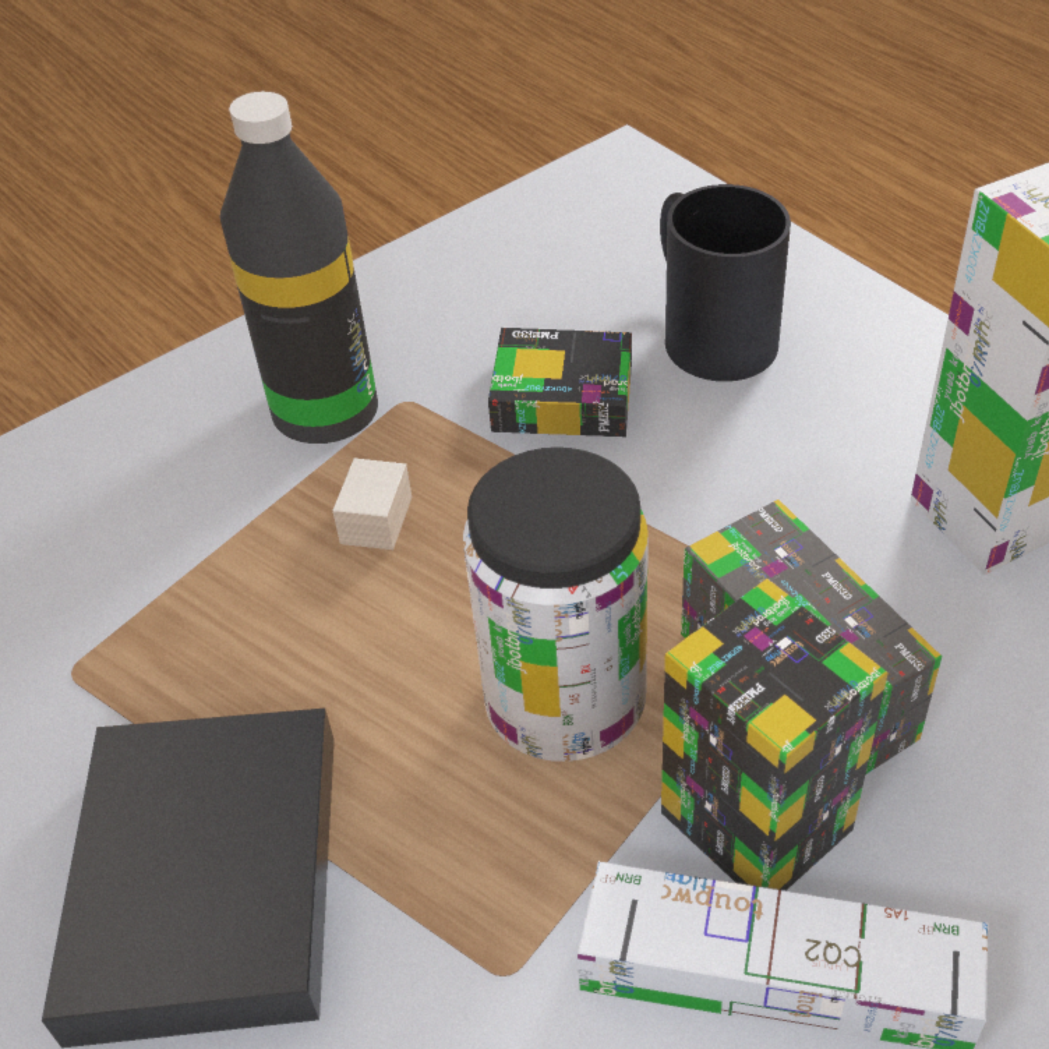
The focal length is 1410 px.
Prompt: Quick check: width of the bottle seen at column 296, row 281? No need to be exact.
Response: ~7 cm

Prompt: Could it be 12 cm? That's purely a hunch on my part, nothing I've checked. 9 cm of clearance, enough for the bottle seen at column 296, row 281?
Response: yes

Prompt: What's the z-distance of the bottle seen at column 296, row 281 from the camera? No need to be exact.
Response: ~79 cm

